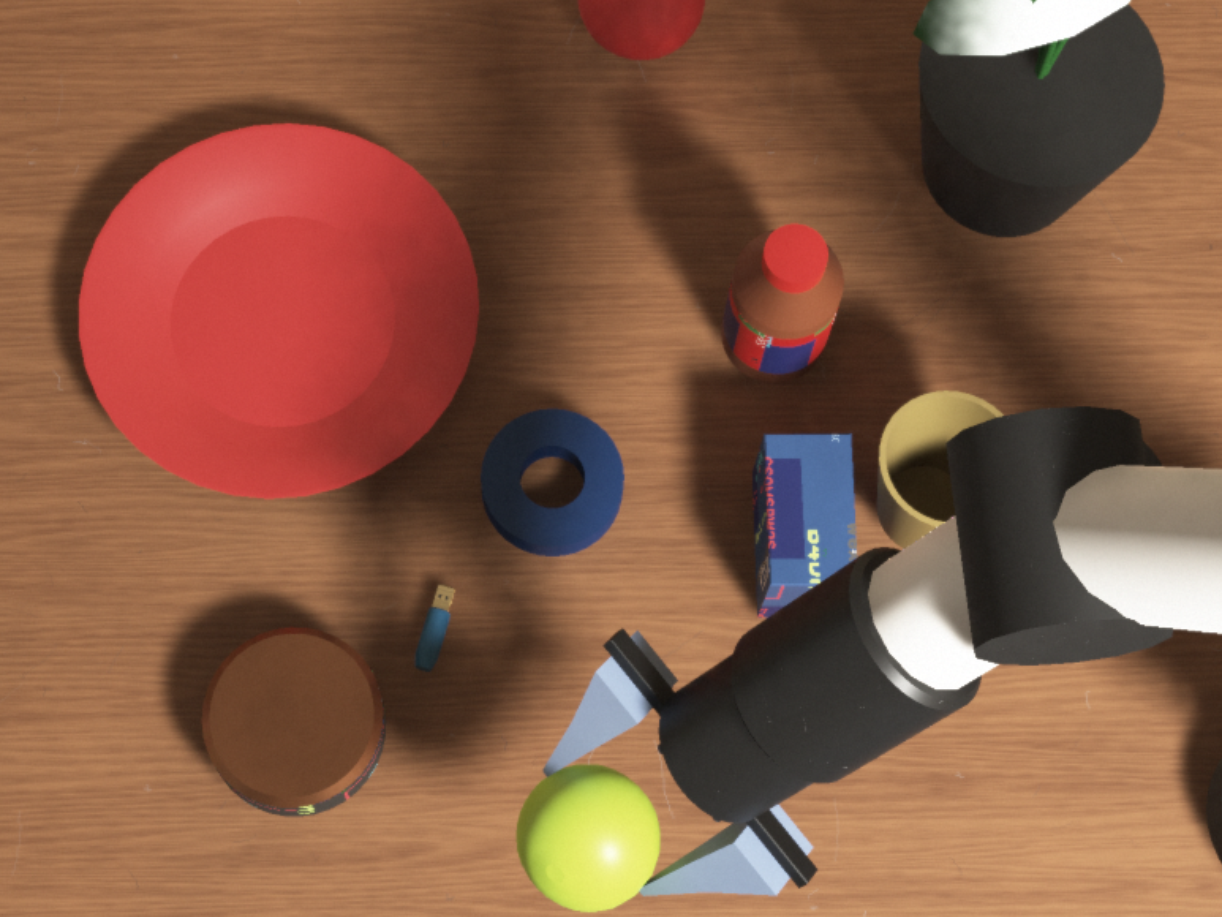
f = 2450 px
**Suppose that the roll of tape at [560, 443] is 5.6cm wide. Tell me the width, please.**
5.6cm

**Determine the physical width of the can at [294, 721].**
6.8cm

